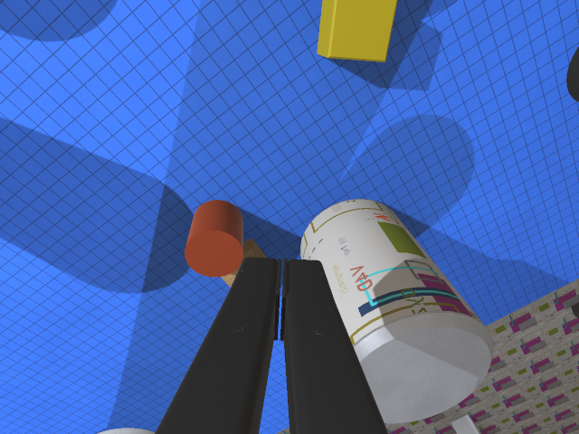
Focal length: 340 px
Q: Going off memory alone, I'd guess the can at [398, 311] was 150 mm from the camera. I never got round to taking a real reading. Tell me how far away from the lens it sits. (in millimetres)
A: Approximately 137 mm.
